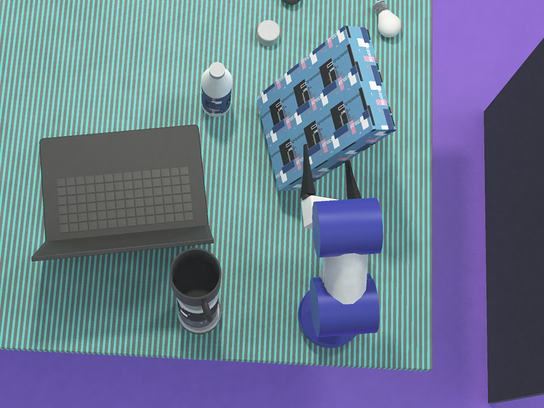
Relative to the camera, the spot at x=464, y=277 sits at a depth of 2.7 m.
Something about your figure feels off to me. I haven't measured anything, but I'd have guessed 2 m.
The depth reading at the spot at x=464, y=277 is 2.7 m.
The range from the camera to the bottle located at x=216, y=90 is 1.9 m.
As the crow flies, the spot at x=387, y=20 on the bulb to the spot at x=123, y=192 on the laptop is 0.7 m.
